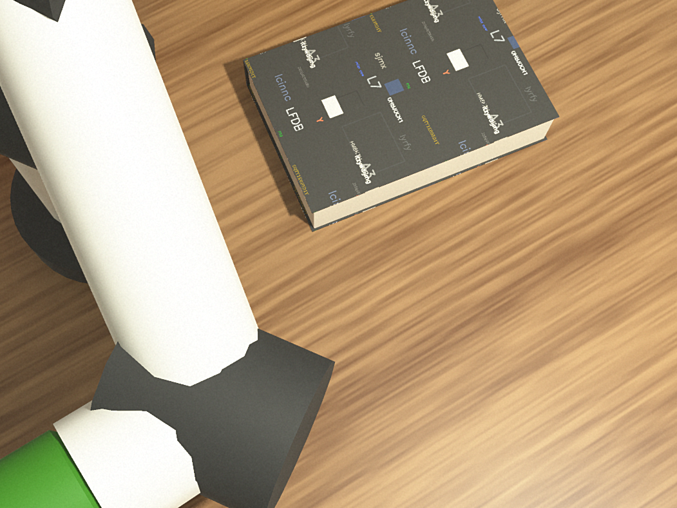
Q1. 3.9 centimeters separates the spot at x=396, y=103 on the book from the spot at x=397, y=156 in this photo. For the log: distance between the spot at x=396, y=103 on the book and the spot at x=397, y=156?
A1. 3.9 centimeters

